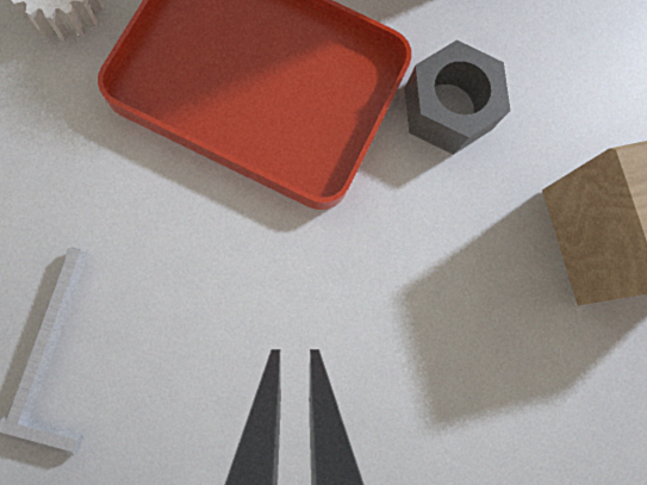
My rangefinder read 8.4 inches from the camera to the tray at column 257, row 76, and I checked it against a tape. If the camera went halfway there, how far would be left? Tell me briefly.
That comes to 4.2 inches.

